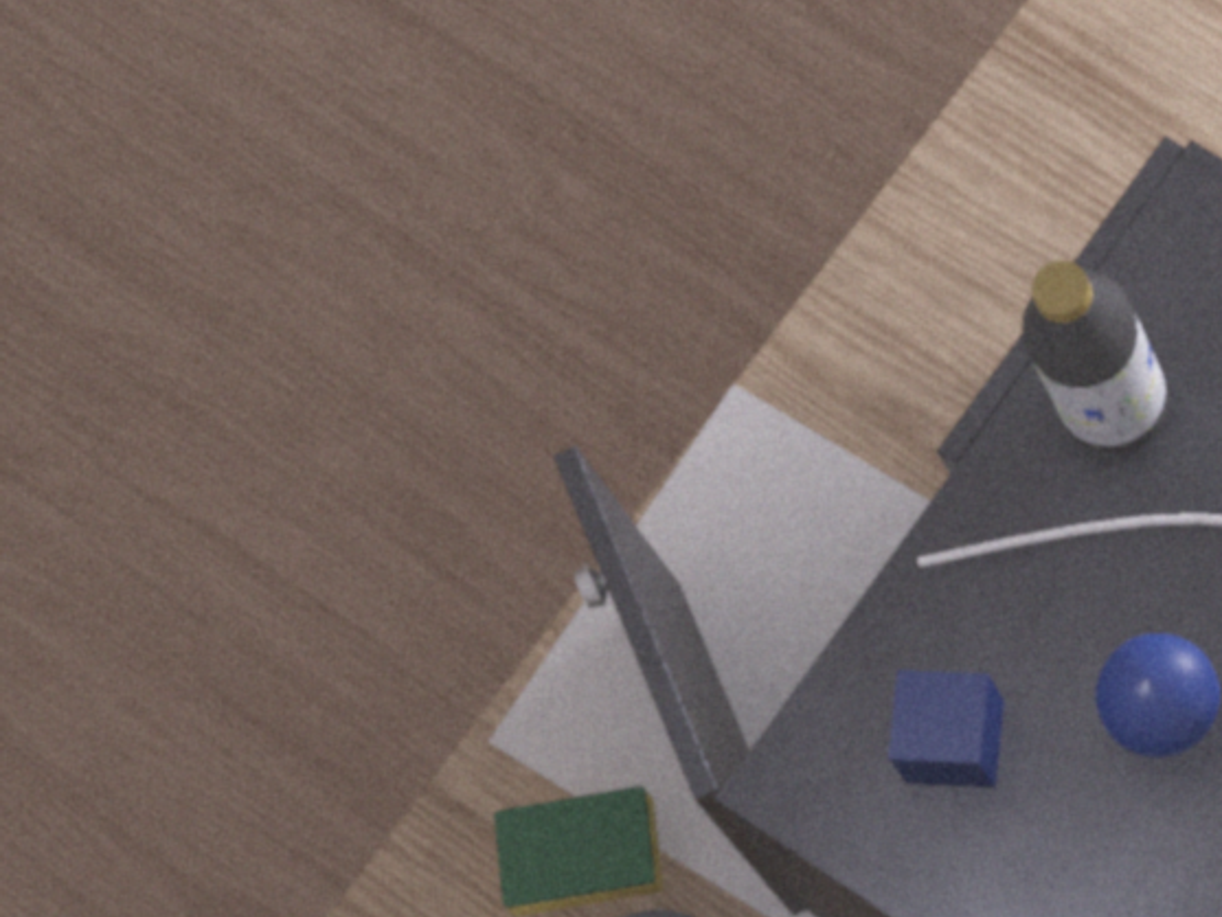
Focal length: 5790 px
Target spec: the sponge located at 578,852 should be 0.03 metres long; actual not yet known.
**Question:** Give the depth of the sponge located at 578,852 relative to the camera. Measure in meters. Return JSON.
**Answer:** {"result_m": 3.42}

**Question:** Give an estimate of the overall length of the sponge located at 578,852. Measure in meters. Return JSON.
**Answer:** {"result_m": 0.1}

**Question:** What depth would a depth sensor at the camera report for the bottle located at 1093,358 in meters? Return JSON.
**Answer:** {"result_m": 3.06}

